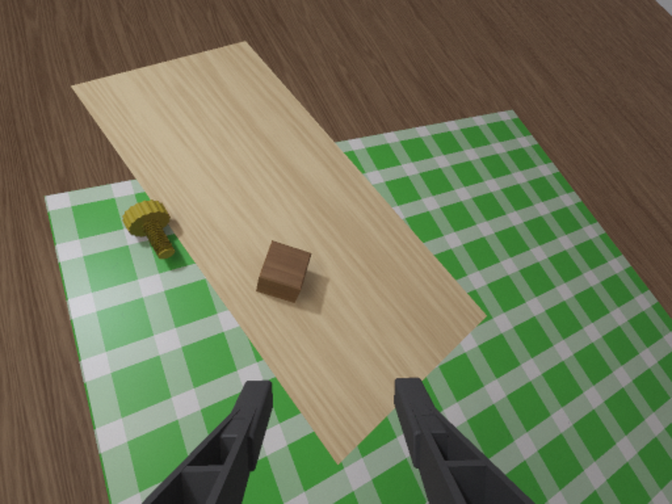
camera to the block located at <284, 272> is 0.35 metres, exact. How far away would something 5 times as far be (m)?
1.75

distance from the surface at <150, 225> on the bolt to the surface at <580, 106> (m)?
2.8

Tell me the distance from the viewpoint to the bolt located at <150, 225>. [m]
0.35

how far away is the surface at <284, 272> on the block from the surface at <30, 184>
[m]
1.36

